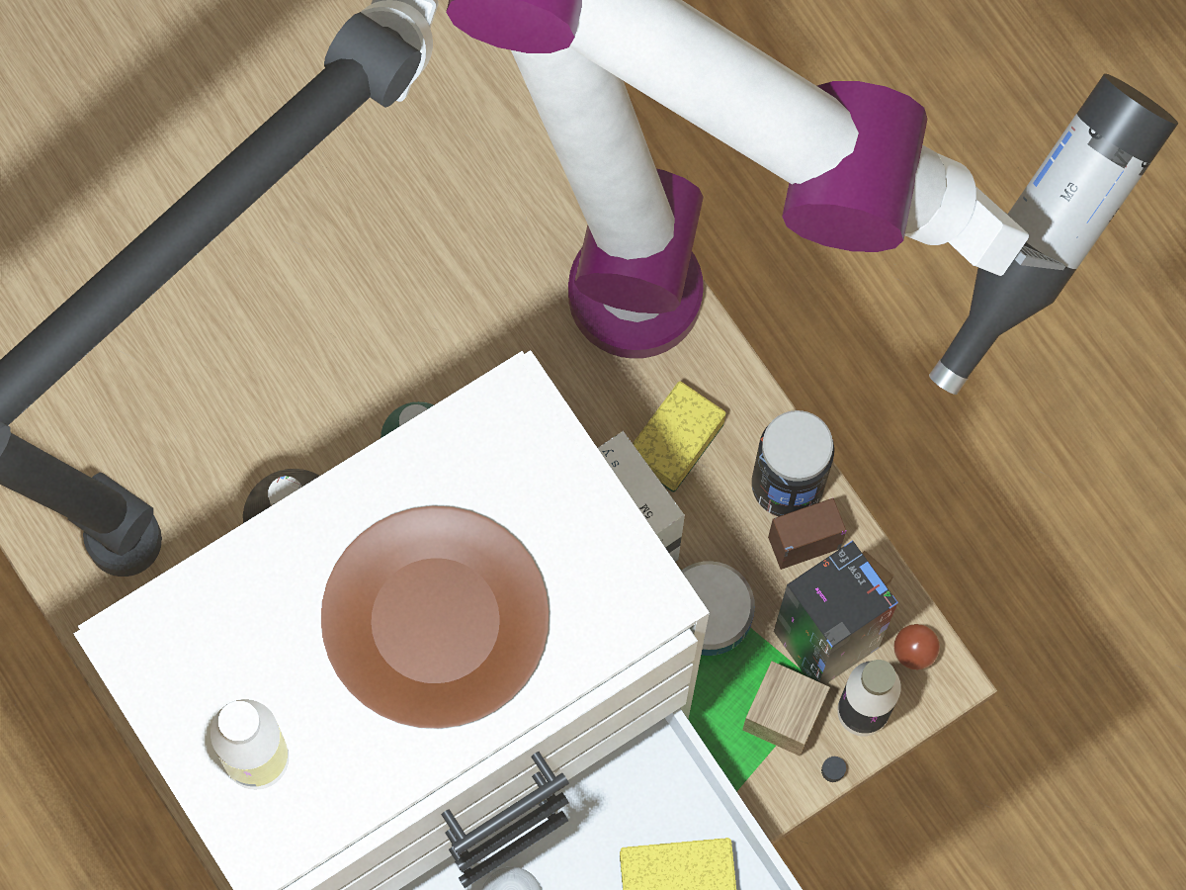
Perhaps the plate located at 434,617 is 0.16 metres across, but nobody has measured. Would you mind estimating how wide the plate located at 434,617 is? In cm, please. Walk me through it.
Depth ≈ 255.6 cm
Edges: (333, 667), (536, 566)
Span in pixels = √((536 − 333)² + (667 − 566)²) = 227 px
Focal length ≈ 3230 px
Physical span = depth × span in pixels ÷ focal length = 255.6 × 227 ÷ 3230 = 18.0 cm
